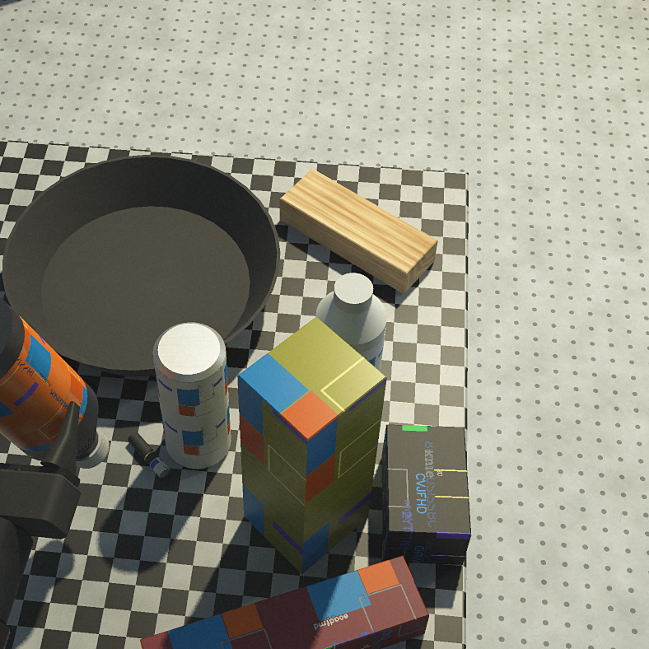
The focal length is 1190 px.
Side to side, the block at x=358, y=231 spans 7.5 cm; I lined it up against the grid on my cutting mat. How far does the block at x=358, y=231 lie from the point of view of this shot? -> The depth is 141.8 cm.
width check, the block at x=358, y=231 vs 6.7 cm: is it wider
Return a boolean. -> True
